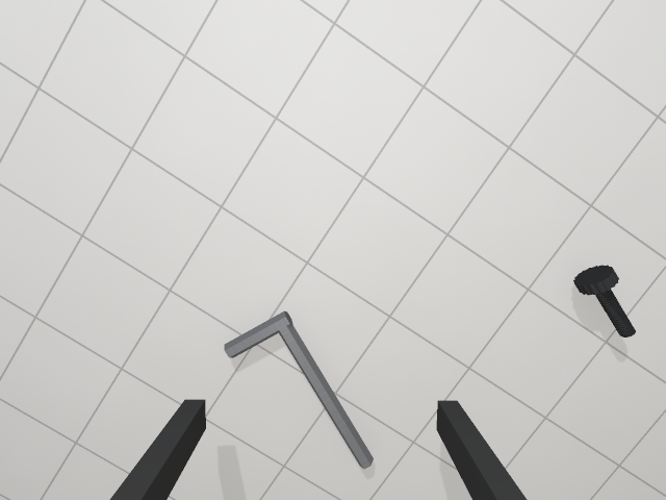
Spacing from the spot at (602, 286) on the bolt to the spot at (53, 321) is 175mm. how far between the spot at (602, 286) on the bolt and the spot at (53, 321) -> 175mm
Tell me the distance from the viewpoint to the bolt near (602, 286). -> 110mm
